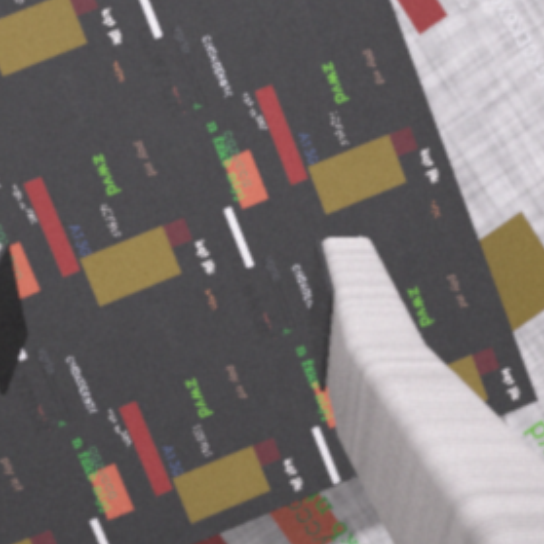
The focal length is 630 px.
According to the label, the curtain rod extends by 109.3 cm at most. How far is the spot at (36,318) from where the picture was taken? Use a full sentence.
The camera is separated from the spot at (36,318) by 20.2 cm.
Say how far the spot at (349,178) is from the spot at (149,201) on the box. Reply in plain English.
Straight-line distance, the spot at (149,201) on the box to the spot at (349,178): 6.6 cm.
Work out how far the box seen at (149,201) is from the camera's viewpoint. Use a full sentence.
The box seen at (149,201) has a depth from the camera of 19.9 cm.
